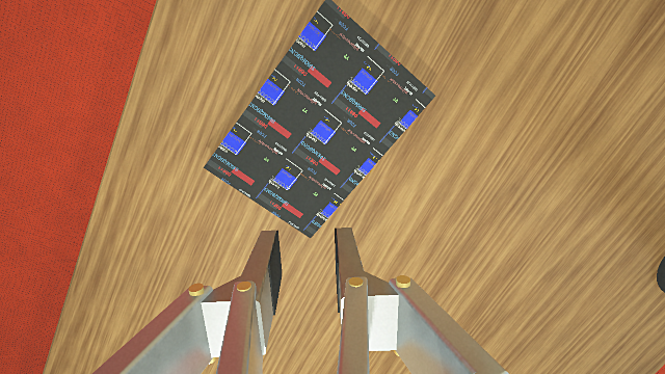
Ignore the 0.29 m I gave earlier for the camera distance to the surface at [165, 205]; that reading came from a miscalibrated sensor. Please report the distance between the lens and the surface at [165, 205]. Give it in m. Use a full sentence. The camera is separated from the surface at [165, 205] by 0.354 m.
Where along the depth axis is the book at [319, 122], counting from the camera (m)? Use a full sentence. The camera sees the book at [319, 122] at a depth of 0.315 m.
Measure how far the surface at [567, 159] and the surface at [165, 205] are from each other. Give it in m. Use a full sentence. Measured in 3D, the distance from the surface at [567, 159] to the surface at [165, 205] is 0.391 m.
